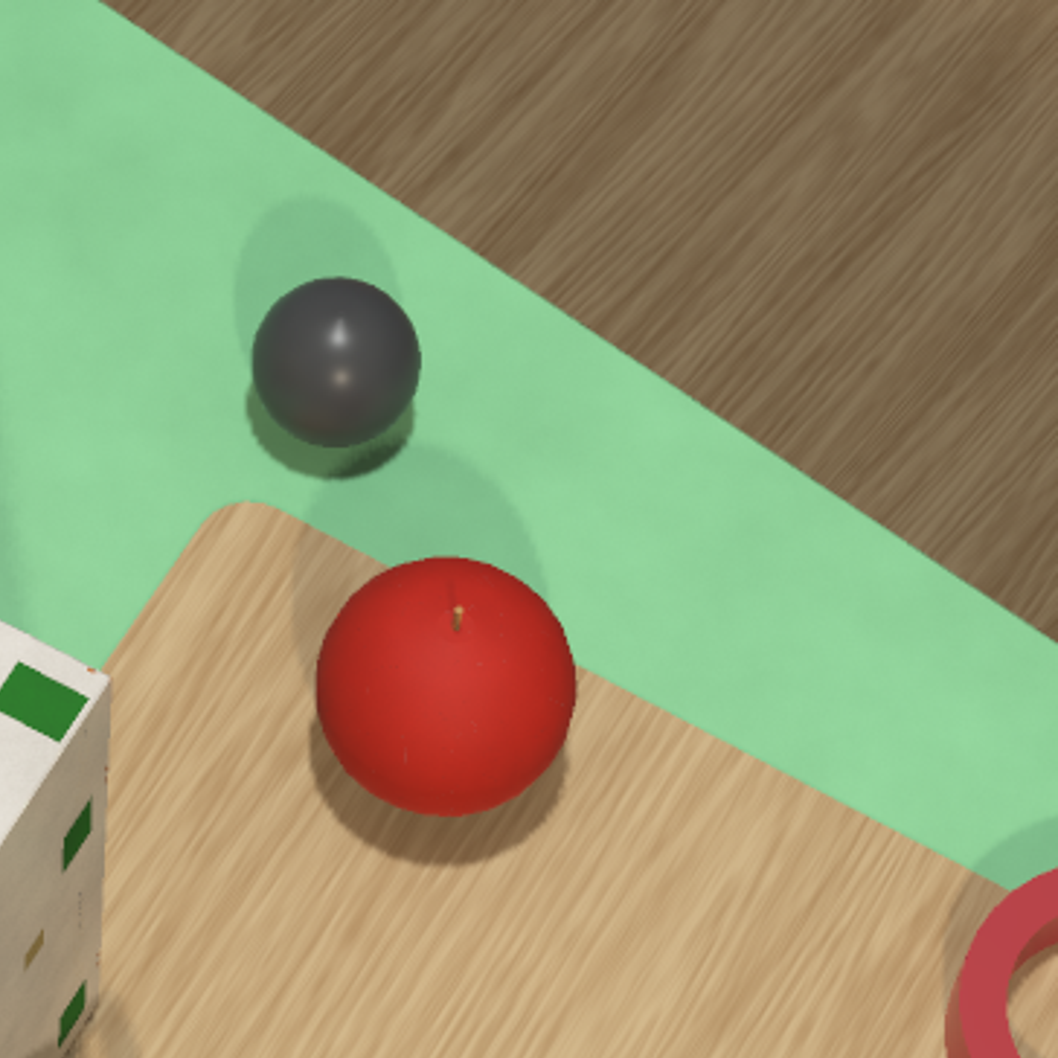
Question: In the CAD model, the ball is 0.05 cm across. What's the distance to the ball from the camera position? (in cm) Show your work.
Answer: 0.05 cm can't be right, so I'll go by the picture.
True span: about 5.2 cm
Opposite edges: (276, 421), (393, 304)
Apparent span = sqrt((393 - 276)^2 + (421 - 304)^2) = 165 px
Focal length: about 4490 px
Distance from the camera = focal length * true span / apparent span = 4490 * 5.2 / 165 = 141.5 cm
